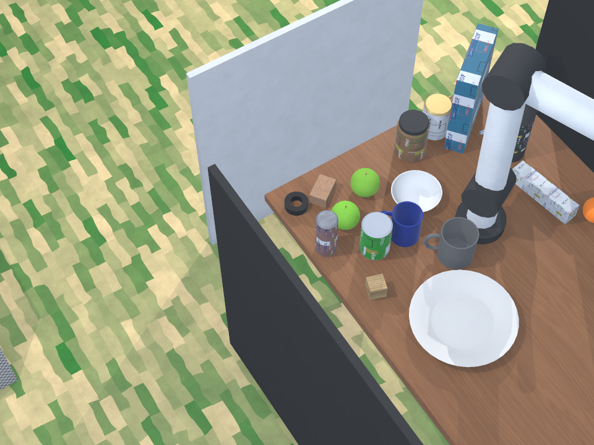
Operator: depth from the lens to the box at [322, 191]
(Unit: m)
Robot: ~2.61 meters
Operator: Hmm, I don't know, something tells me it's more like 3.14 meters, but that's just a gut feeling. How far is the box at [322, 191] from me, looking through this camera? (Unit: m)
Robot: ~2.61 meters
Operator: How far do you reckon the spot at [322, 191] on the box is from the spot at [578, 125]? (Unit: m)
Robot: ~0.72 meters
